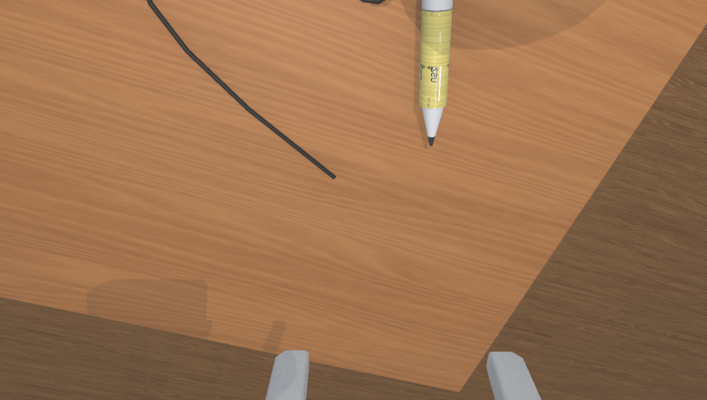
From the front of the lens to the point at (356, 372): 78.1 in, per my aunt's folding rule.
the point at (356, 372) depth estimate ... 78.1 in
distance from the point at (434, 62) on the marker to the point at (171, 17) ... 7.6 in
